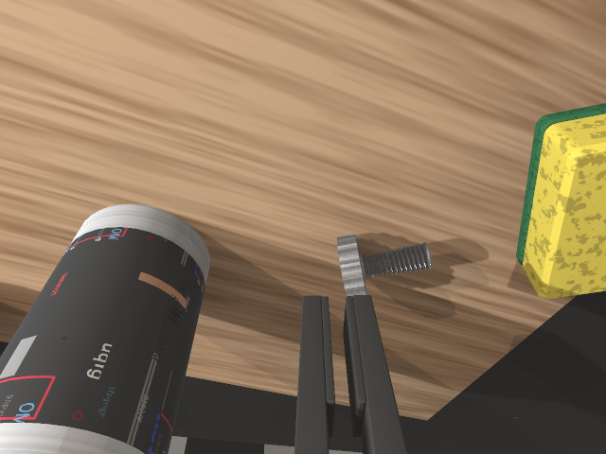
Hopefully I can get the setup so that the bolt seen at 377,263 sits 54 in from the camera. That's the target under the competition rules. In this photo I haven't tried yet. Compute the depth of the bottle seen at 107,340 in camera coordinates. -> Looks like 5 in.
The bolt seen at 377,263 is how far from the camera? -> Around 7 in.
